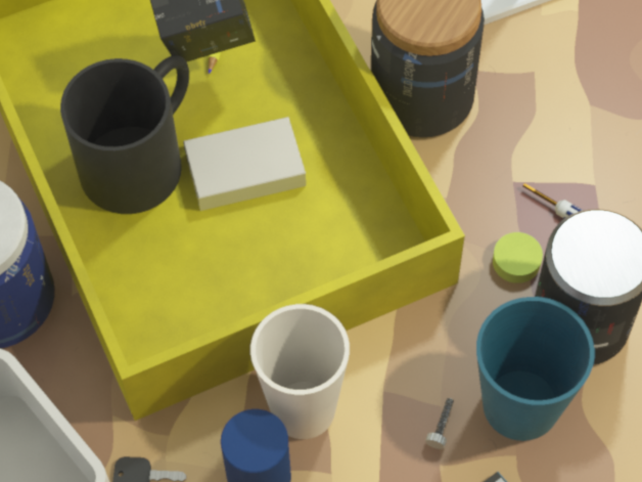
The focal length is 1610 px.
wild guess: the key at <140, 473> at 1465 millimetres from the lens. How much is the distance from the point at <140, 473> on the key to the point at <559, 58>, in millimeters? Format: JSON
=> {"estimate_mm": 476}
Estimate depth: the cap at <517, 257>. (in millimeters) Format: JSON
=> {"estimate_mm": 1197}
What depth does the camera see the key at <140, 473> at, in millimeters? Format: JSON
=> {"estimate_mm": 1131}
